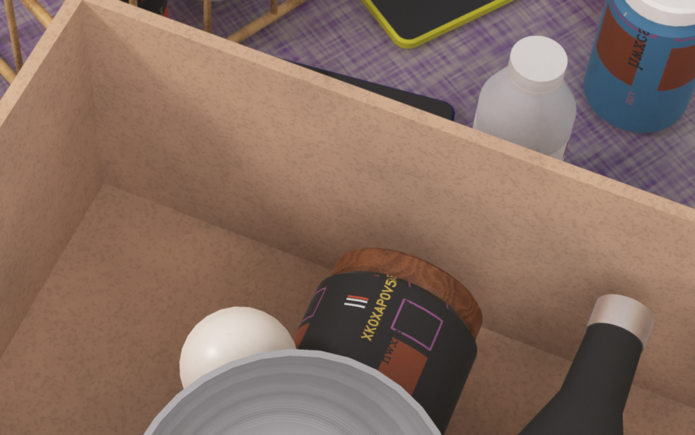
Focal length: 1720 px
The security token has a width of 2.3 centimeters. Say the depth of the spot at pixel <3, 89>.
Around 103.8 centimeters
